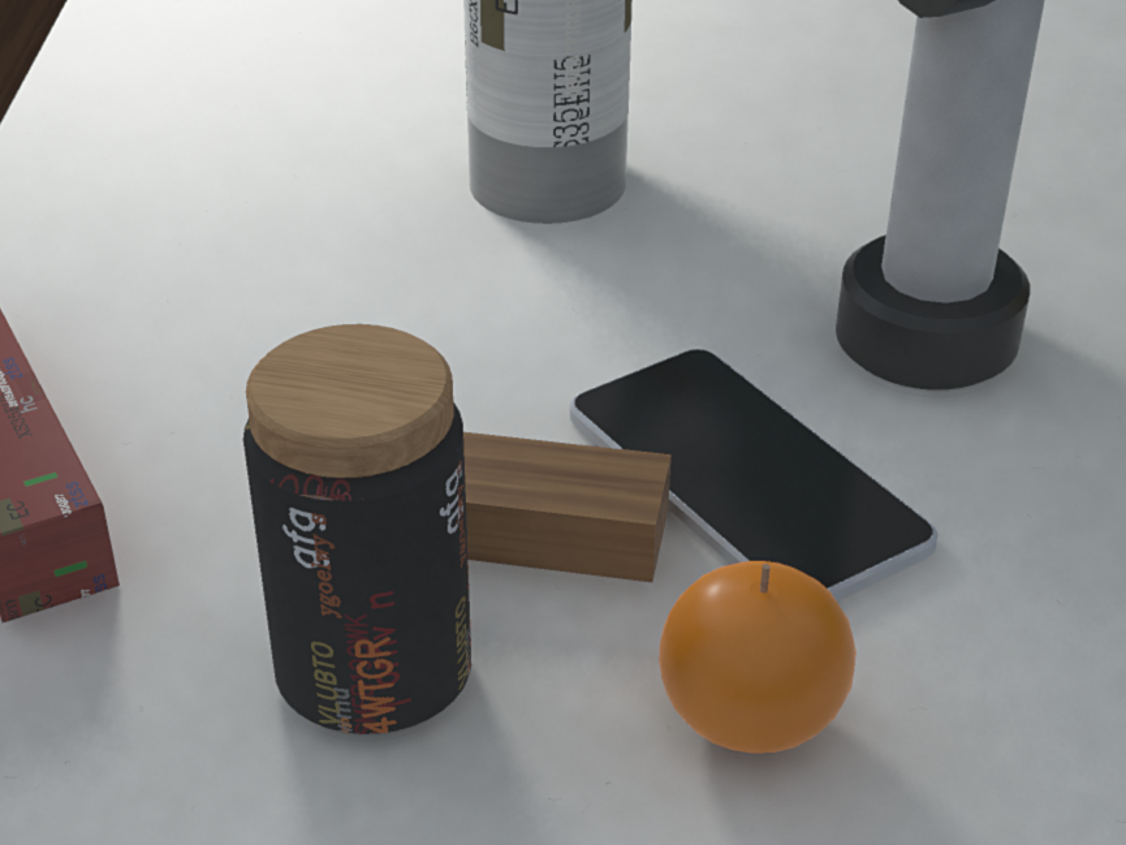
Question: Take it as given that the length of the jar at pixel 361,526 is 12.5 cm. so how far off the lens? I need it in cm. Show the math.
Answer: Real span = 12.5 cm (from the question)
Opposite edges: (349, 324), (364, 733)
Span in pixels = sqrt((364 - 349)**2 + (733 - 324)**2) = 409 px
Focal length ~ 1870 px
Distance from the camera = focal length * real span / span in pixels = 1870 * 12.5 / 409 = 57.2 cm
